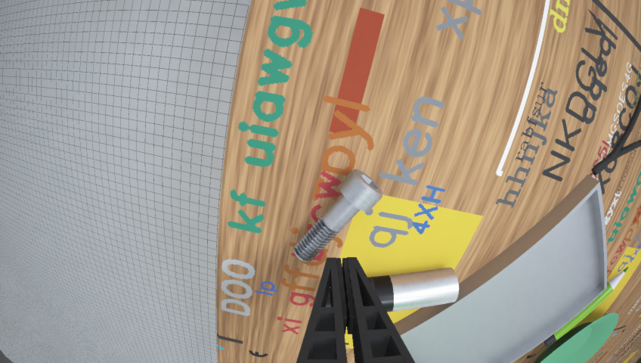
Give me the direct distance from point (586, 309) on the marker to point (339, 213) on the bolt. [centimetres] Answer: ~24.5 cm
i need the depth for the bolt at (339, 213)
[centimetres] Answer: ~11 cm
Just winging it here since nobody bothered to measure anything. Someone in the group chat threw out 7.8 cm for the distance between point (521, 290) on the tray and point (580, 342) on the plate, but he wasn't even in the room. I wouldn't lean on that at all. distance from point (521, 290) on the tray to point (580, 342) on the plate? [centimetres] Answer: ~19.6 cm
